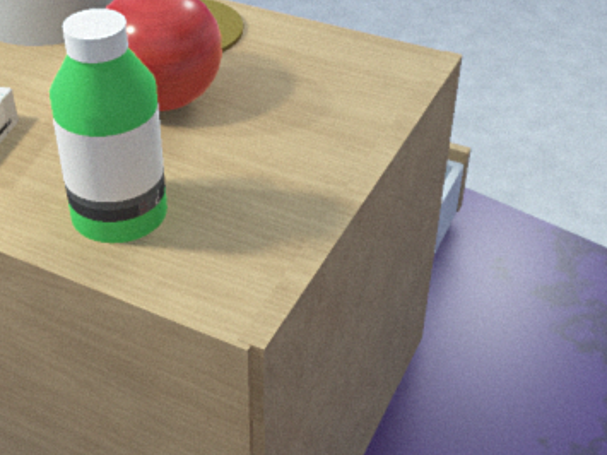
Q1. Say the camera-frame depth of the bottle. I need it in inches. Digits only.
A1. 17.5

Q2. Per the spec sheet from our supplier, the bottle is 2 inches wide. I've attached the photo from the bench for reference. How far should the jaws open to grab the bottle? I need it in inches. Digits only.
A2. 2

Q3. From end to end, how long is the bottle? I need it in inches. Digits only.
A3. 4.8

